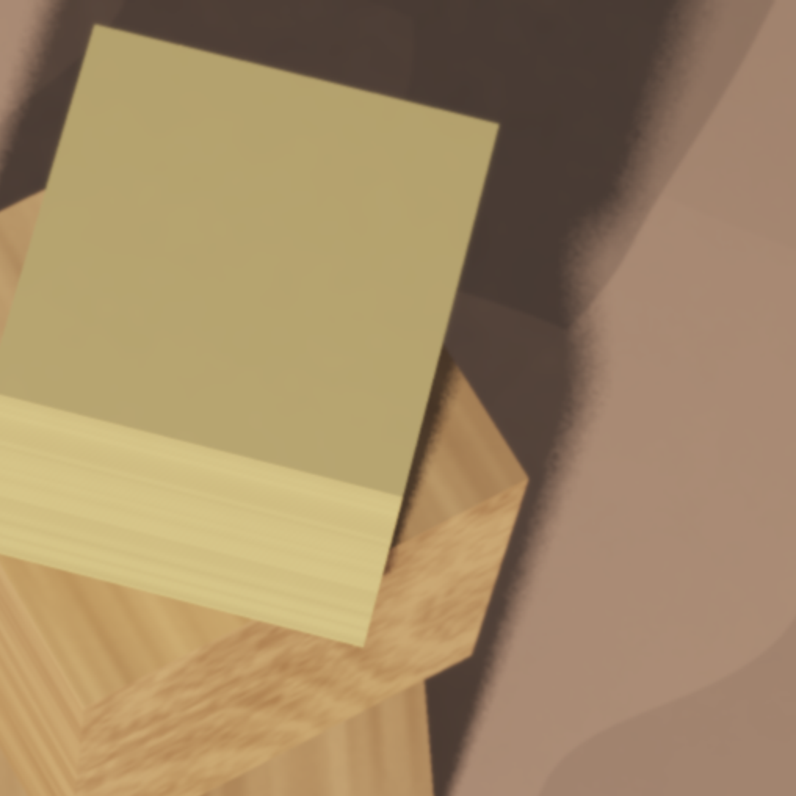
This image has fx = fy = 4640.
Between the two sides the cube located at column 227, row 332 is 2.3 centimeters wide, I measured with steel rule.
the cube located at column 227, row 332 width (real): 2.3 centimeters
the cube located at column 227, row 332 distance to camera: 25.2 centimeters
